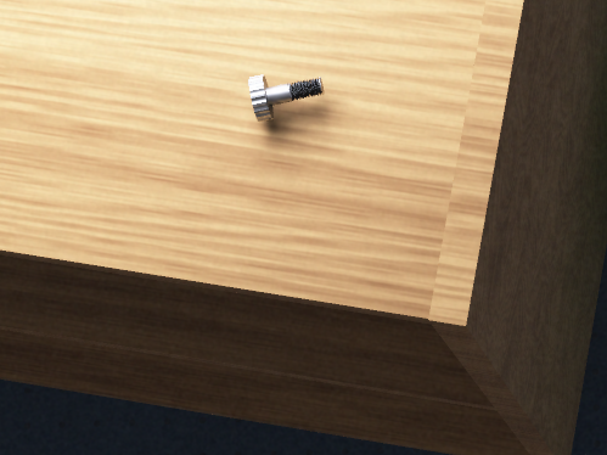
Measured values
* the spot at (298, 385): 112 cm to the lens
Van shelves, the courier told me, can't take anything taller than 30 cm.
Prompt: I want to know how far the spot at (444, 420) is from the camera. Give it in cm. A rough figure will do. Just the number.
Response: 111

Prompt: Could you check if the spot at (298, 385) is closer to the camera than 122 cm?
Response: Yes.

